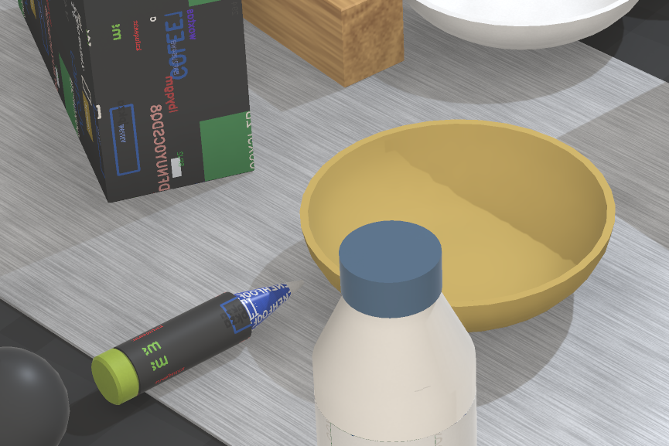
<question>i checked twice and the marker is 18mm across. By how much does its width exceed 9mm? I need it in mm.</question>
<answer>9</answer>
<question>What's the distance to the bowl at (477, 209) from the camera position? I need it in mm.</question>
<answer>927</answer>
